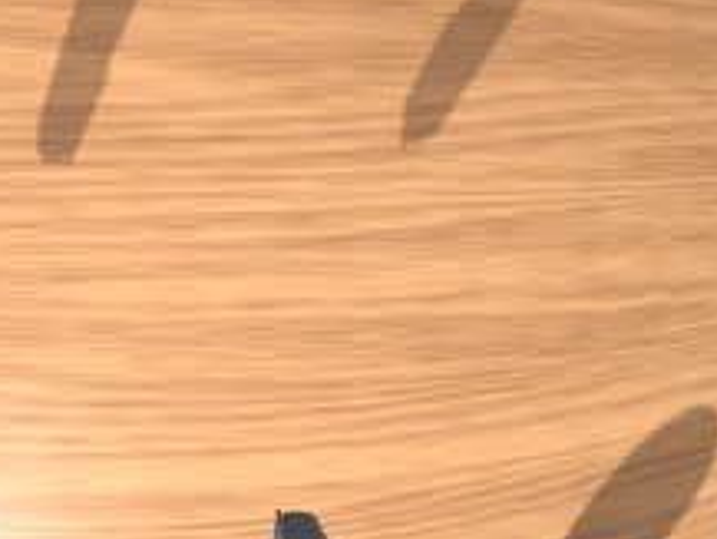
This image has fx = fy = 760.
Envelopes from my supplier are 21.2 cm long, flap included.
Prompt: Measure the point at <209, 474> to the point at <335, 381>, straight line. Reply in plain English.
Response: The point at <209, 474> and the point at <335, 381> are 4 cm apart.

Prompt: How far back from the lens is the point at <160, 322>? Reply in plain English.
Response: Seen from the camera, the point at <160, 322> lies at a depth of 18 cm.

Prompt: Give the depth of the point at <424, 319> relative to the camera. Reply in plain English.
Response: The depth of the point at <424, 319> is 20.1 cm.

